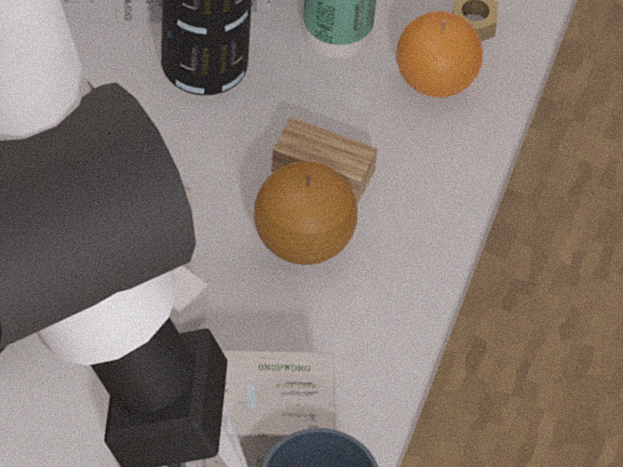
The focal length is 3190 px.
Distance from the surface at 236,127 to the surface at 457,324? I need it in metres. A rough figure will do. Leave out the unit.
0.9

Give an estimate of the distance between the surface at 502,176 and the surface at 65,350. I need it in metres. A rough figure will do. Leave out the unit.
0.7

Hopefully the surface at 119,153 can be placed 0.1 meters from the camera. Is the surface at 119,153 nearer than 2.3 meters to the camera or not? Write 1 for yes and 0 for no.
1

